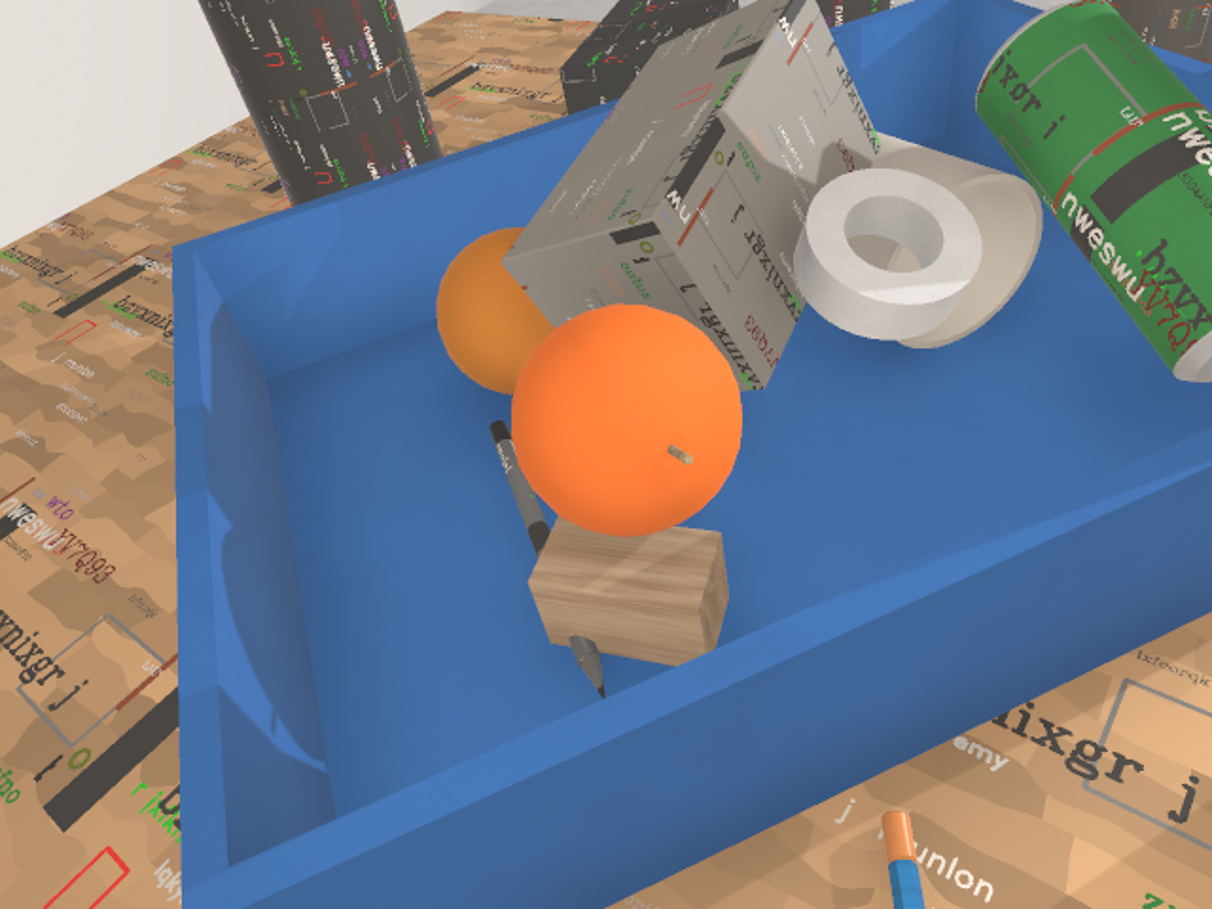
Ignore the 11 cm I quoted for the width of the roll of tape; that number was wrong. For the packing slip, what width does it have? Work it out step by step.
Depth ≈ 27.7 cm
Edge pixels: (803, 226), (968, 282)
Apparent size = √((968 − 803)² + (282 − 226)²) = 174 px
Focal length ≈ 880 px
True size = depth × apparent size / focal length = 27.7 × 174 / 880 = 5.5 cm
